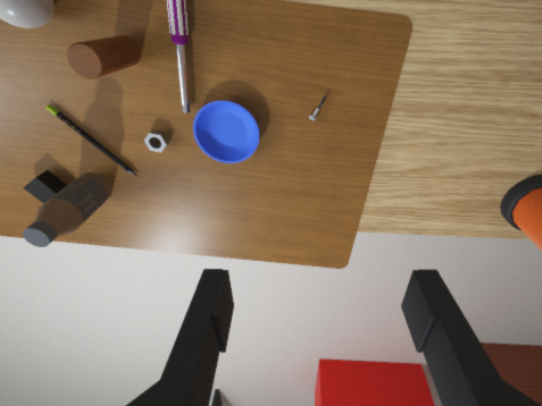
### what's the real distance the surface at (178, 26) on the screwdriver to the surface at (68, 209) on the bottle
26.5 centimeters.

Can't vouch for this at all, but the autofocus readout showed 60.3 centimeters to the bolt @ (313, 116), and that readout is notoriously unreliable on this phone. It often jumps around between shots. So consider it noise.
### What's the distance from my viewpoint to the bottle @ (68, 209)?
40.2 centimeters.

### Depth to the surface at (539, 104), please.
33.8 centimeters.

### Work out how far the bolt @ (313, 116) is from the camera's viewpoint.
37.1 centimeters.

